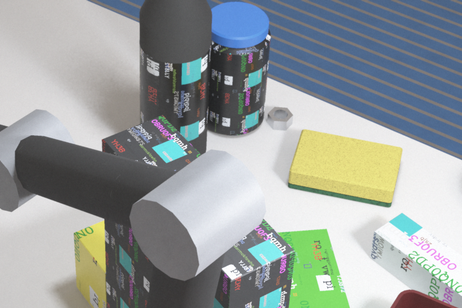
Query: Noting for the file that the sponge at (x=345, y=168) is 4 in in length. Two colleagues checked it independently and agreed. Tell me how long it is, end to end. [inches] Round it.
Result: 4 in.
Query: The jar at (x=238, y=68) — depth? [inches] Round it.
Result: 48 in from the camera.
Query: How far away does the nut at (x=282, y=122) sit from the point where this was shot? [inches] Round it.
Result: 51 in from the camera.
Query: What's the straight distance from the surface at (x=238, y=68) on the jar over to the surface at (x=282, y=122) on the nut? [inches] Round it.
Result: It comes to 4 in.
